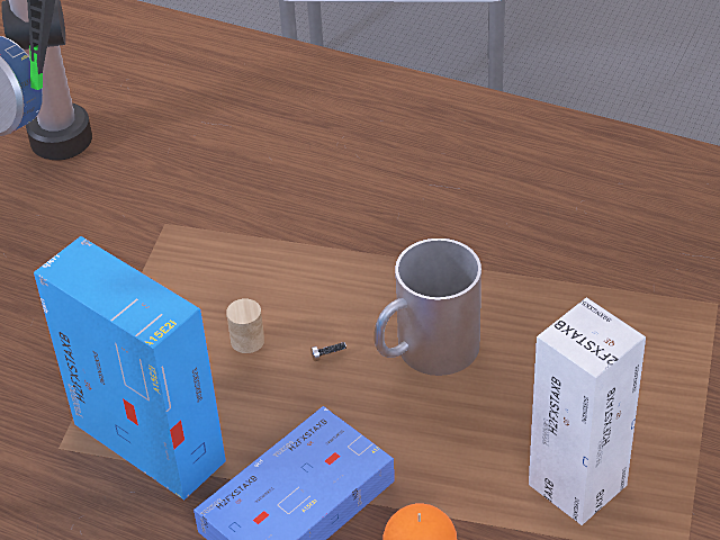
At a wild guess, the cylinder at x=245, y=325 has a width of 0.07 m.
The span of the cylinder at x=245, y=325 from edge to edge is 0.03 m.
